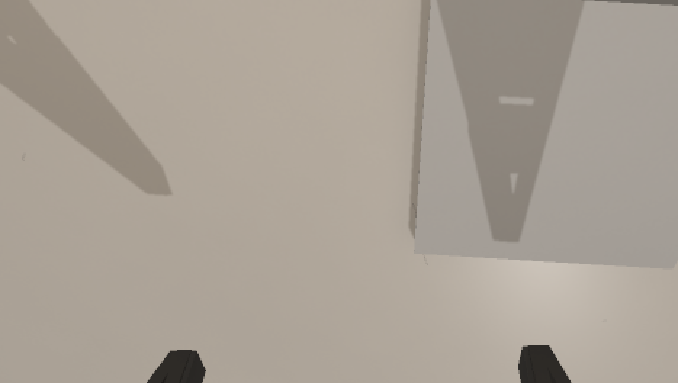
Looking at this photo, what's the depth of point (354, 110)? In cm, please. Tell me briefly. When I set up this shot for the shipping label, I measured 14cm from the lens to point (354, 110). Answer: From what you told me, 14 centimeters.
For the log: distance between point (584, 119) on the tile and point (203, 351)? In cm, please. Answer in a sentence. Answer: I get 16.1 centimeters.
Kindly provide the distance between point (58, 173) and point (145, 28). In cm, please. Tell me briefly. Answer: 5.8 centimeters
